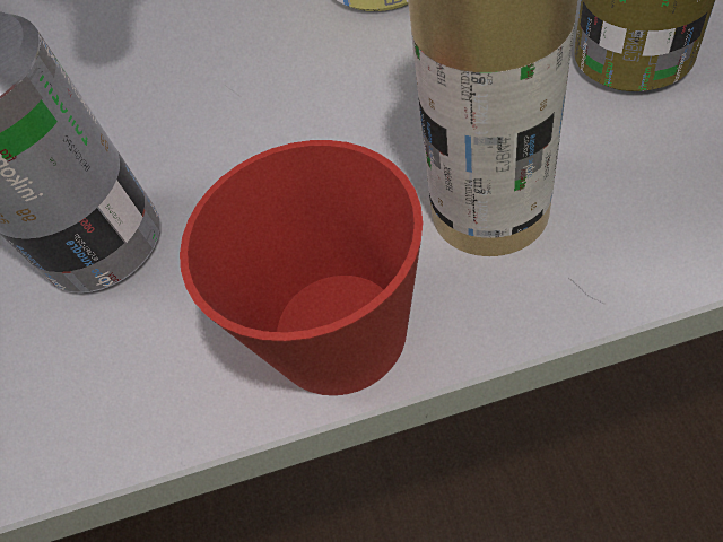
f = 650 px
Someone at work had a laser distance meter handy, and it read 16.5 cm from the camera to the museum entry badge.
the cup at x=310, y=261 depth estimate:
29.9 cm
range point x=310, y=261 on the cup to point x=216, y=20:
23.5 cm
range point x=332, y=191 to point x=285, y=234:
3 cm
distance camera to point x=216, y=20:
44.6 cm
